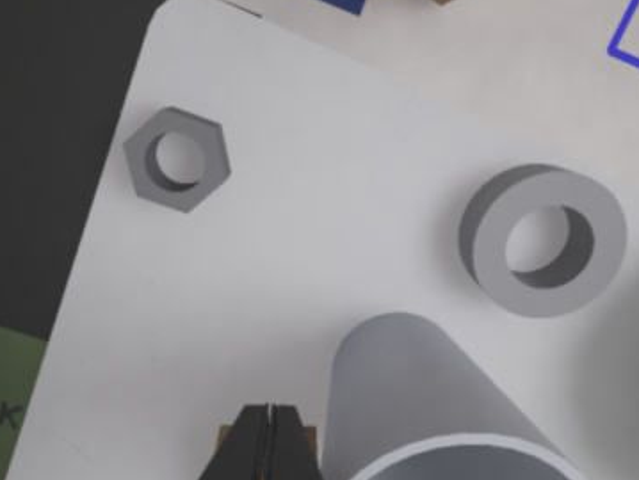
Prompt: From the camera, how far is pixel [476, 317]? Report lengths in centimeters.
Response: ~22.3 cm.

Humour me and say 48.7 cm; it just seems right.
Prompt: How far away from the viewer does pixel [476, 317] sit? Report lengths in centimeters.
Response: ~22.3 cm.

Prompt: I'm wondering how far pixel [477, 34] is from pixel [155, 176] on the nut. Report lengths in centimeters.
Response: ~12.6 cm.

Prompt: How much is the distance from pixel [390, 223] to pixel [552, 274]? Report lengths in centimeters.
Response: ~6.6 cm.

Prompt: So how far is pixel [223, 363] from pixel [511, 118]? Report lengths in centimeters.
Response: ~15.1 cm.

